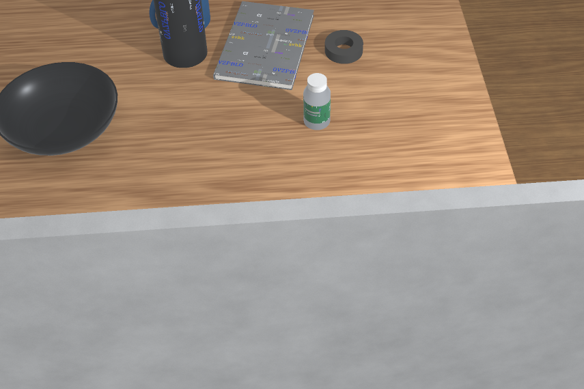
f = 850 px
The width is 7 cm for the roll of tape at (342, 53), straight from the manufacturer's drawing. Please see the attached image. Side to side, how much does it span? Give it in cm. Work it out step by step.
Physical span = 7.0 cm (given)
There's nothing to calculate: the width is 7.0 cm.
